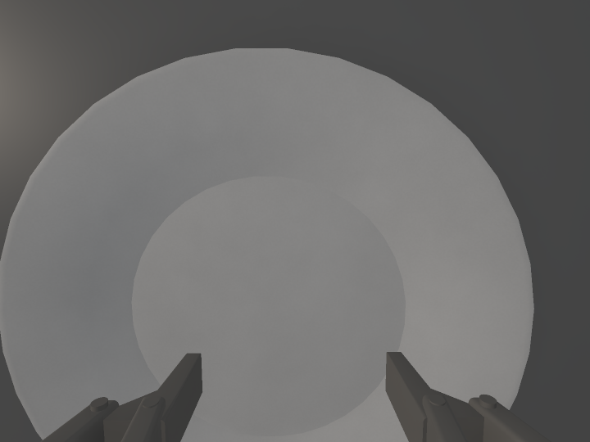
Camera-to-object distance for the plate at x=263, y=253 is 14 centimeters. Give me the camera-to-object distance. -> 14 centimeters.
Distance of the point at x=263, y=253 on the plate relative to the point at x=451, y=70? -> Approx. 10.6 centimeters.
